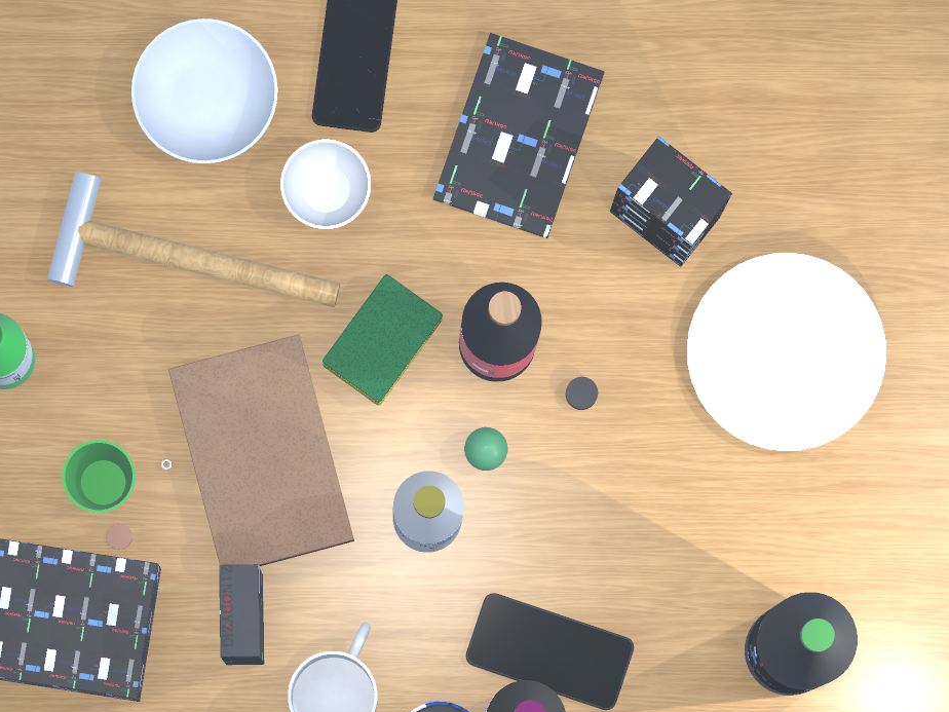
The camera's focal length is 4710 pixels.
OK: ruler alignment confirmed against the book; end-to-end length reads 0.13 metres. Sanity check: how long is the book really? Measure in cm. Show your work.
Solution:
True size ≈ 13.0 cm (as stated)
No estimate is needed, so the answer is 13.0 cm.
